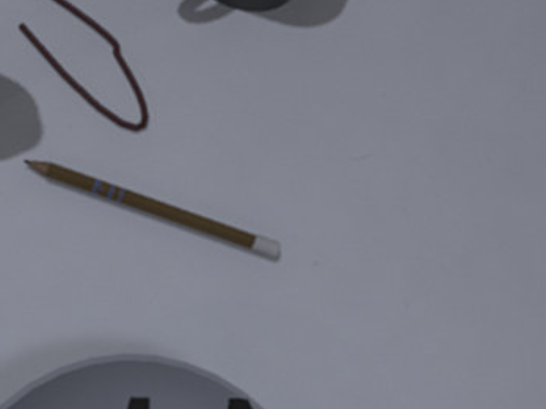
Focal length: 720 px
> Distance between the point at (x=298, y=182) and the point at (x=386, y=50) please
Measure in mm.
Roughly 131 mm.
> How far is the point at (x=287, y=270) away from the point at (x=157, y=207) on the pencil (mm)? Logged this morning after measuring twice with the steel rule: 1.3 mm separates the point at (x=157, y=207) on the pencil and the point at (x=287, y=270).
That 1.3 mm doesn't fit this picture. I'd estimate 82 mm.
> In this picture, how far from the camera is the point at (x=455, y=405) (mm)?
Roughly 415 mm.
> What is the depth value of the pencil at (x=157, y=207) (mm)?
Roughly 391 mm.
